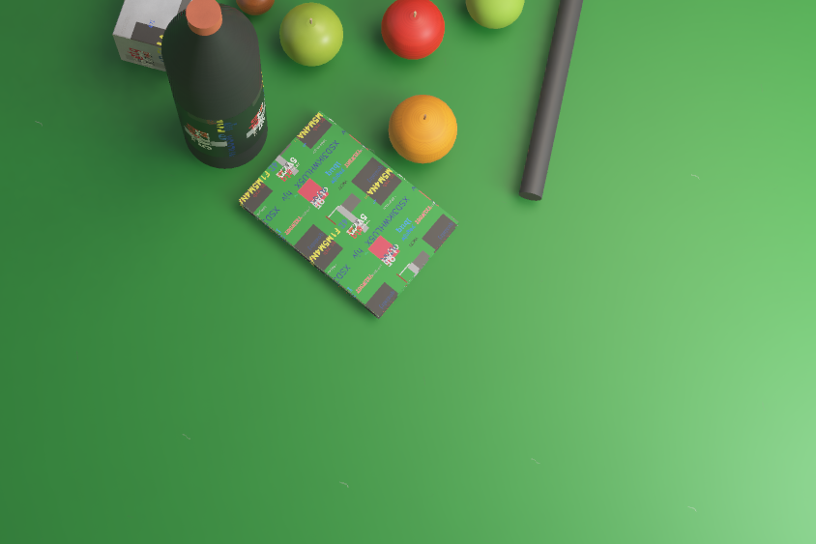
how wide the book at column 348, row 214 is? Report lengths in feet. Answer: 0.4
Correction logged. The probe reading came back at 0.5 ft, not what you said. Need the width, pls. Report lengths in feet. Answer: 0.5
